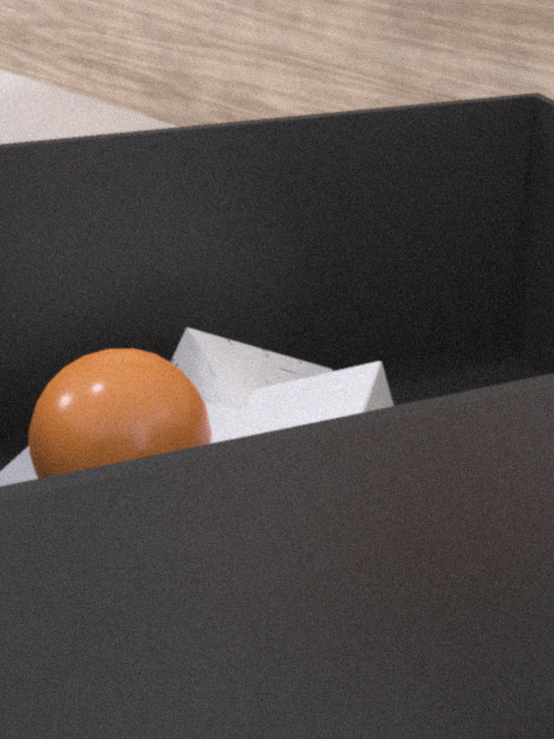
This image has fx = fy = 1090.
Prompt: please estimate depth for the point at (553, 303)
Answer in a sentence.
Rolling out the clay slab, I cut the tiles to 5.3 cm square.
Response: Its depth is about 66.1 cm.

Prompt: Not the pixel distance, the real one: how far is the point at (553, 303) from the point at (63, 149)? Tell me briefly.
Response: About 30.6 cm, straight-line.

